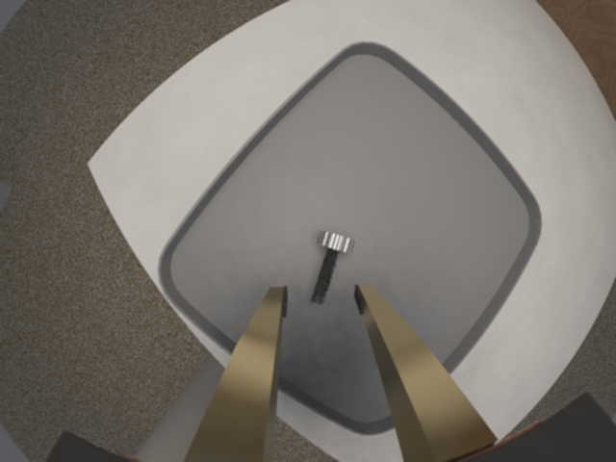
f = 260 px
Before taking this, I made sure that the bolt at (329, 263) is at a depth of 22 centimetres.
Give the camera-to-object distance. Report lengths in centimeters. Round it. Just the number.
22
